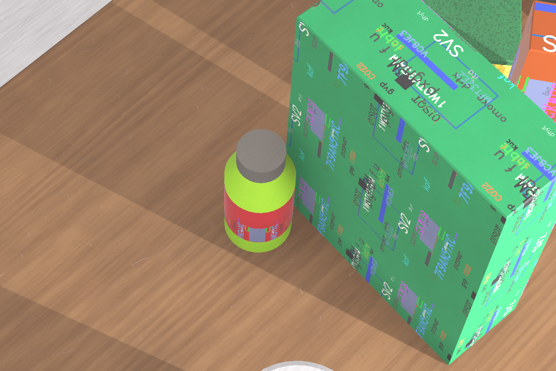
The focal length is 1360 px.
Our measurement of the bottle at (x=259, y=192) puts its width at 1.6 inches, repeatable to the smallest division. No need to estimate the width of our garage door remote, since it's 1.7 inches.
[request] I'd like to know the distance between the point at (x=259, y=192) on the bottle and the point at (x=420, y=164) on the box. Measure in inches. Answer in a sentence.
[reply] It comes to 5.1 inches.
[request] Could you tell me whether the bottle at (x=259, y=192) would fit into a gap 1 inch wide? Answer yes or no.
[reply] No
